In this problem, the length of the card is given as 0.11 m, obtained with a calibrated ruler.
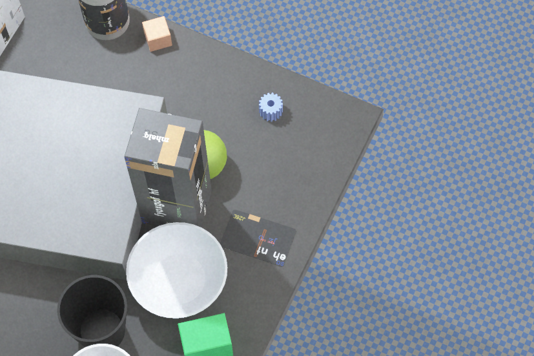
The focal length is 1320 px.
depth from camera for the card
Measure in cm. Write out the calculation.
True size = 11.0 cm (given)
Edges: (226, 227), (289, 248)
Apparent size = sqrt((289 - 226)^2 + (248 - 227)^2) = 66 px
Depth = focal length * true size / apparent size = 1320 * 11.0 / 66 = 220.0 cm
